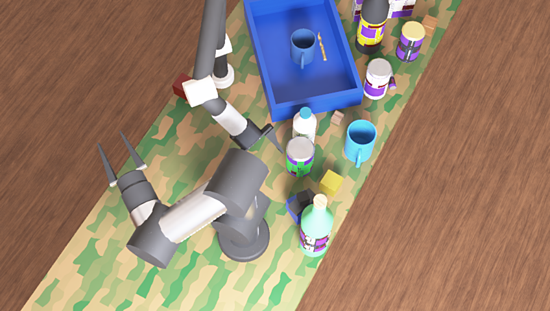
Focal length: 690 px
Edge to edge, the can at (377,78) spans 6cm.
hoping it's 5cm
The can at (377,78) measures 6cm across.
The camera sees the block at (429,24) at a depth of 205cm.
